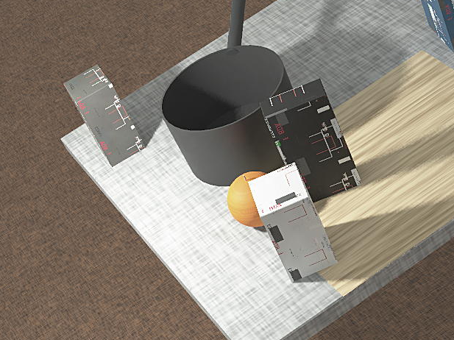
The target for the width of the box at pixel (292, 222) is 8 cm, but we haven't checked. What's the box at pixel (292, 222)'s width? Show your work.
Distance from the camera ≈ 175.5 cm
Opposite edges: (268, 233), (316, 211)
Apparent size = √((316 − 268)² + (233 − 211)²) = 53 px
Focal length ≈ 1340 px
Actual size = distance from the camera × apparent size ÷ focal length = 175.5 × 53 ÷ 1340 = 6.9 cm
